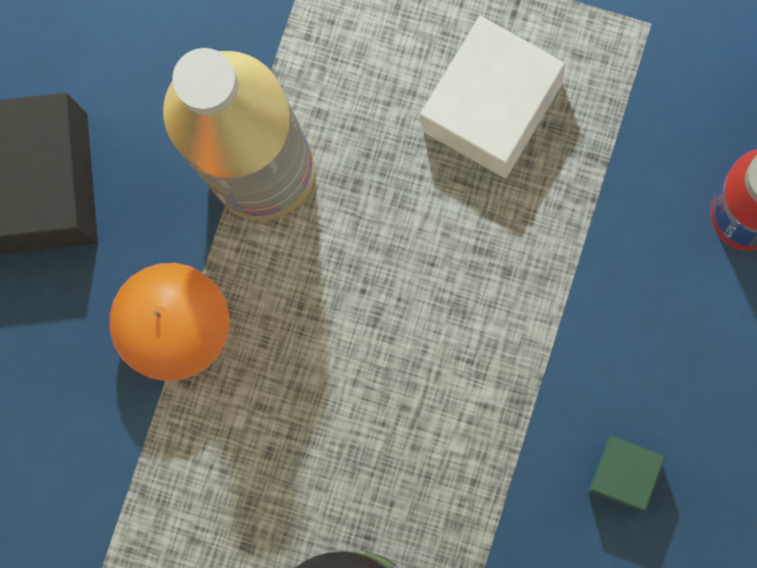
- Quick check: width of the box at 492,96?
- 6.1 cm
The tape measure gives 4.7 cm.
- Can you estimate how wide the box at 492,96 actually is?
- 4.7 cm
